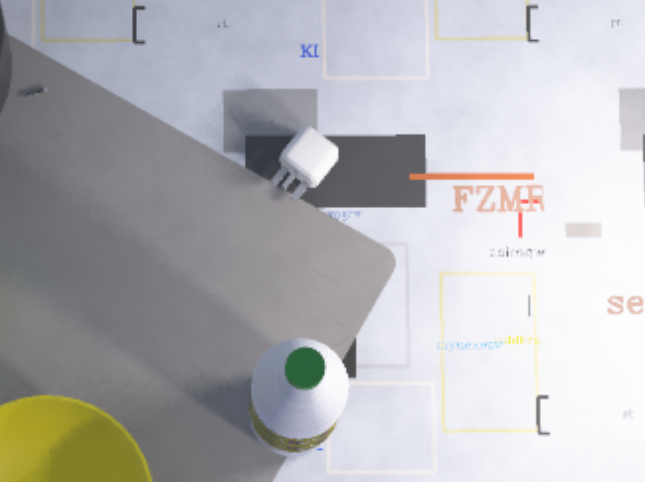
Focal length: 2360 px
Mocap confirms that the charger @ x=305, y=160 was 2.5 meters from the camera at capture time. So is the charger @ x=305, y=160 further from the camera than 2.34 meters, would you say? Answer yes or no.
Yes

